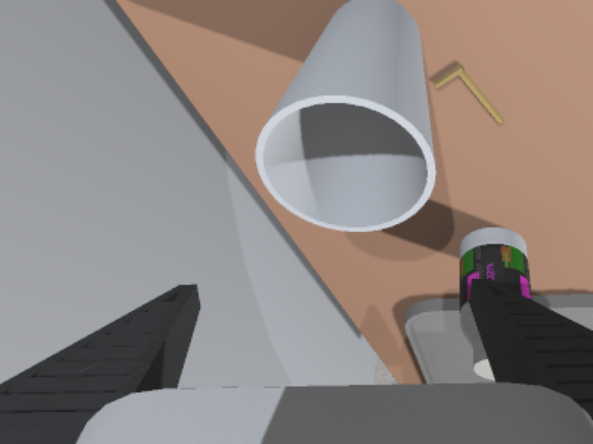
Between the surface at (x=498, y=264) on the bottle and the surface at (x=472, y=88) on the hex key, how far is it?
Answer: 0.12 m
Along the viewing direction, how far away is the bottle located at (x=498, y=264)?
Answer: 0.311 m
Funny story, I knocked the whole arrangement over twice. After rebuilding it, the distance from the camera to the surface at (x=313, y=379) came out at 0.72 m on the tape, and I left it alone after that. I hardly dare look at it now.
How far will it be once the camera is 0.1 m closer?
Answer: 0.62 m
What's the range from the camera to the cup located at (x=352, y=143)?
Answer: 0.228 m
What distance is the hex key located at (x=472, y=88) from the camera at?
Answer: 0.241 m
